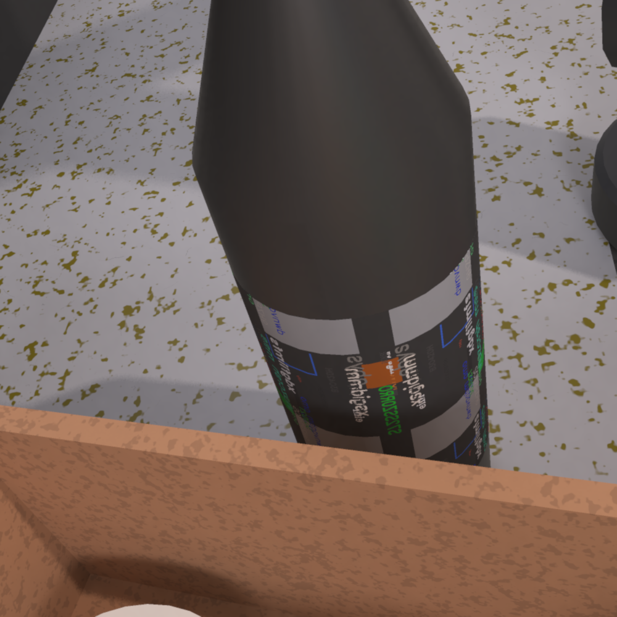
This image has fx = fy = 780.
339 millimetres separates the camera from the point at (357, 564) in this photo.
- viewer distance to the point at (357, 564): 339 millimetres
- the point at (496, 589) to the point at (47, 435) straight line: 196 millimetres
